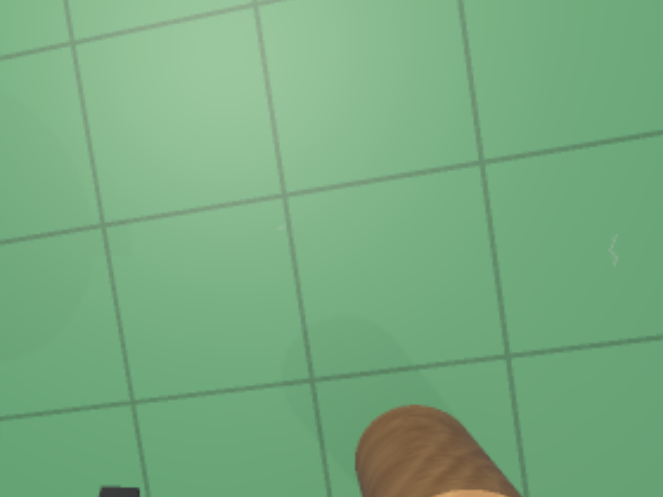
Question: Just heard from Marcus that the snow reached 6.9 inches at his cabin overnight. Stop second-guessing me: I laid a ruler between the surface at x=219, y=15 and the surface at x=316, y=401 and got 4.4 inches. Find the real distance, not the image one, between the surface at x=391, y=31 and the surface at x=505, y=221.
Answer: 2.3 inches

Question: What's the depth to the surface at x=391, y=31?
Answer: 7.7 inches

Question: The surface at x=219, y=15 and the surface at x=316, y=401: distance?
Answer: 4.4 inches

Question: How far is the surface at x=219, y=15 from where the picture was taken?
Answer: 7.6 inches

